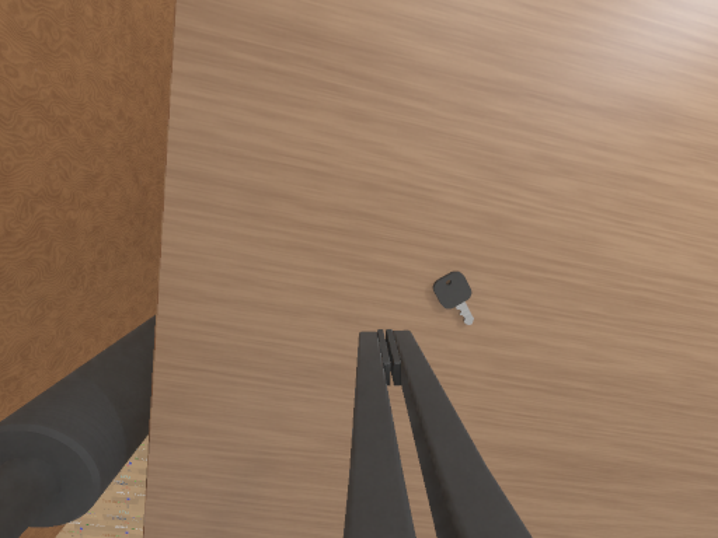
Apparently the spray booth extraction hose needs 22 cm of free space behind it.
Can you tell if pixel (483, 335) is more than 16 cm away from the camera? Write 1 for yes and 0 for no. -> 1
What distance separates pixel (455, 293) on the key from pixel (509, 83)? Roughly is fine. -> About 14 cm.
